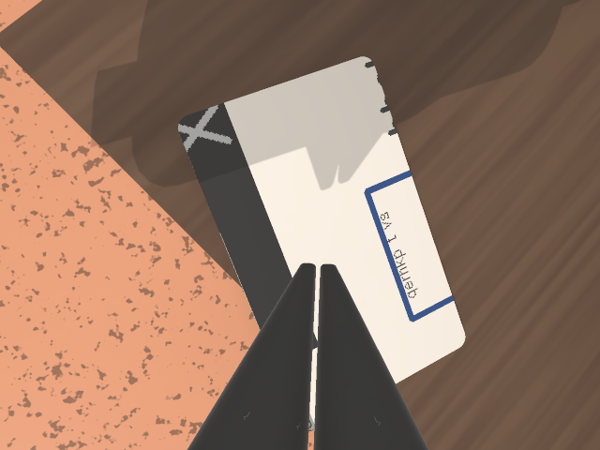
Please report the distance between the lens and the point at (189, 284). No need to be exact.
Approximately 12 centimeters

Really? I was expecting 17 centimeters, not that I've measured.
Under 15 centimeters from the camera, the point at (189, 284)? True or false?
True

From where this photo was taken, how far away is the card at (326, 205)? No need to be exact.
Approximately 13 centimeters

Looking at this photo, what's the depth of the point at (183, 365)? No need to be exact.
Approximately 12 centimeters

